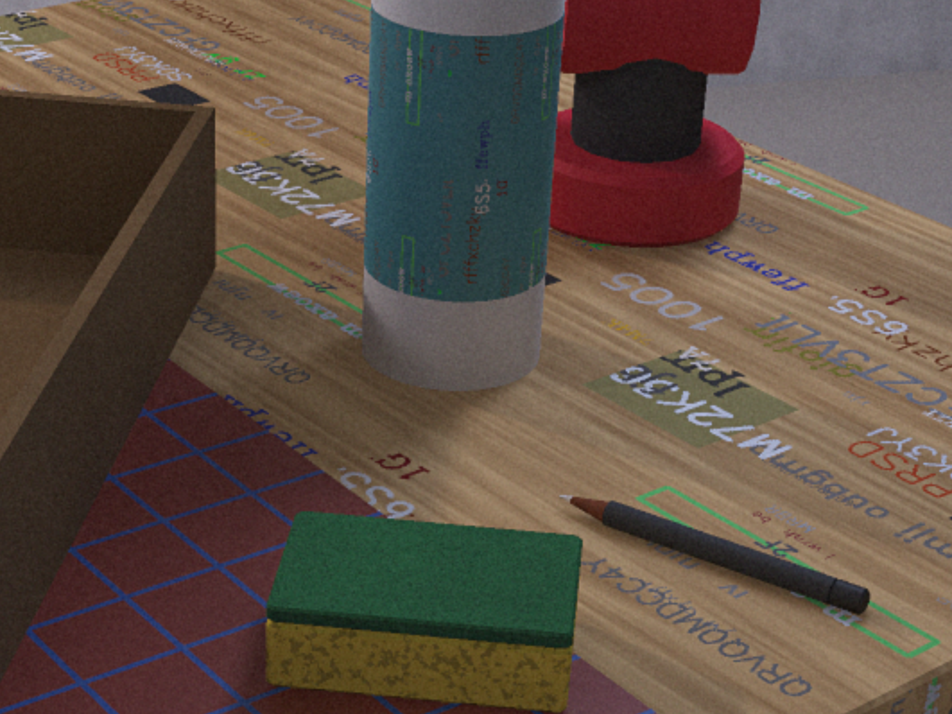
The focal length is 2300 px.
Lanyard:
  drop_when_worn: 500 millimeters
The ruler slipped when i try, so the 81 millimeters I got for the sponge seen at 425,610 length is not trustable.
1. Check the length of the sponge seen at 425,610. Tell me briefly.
The span of the sponge seen at 425,610 along its longest direction is 99 millimeters.
